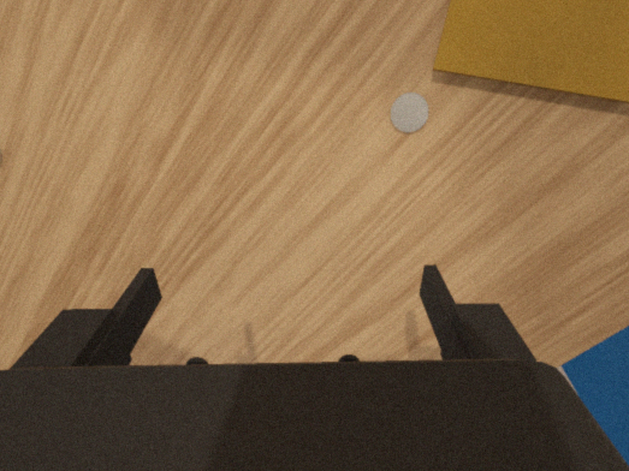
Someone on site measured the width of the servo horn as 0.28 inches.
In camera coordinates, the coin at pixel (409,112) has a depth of 8 inches.
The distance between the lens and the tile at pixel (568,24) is 6 inches.
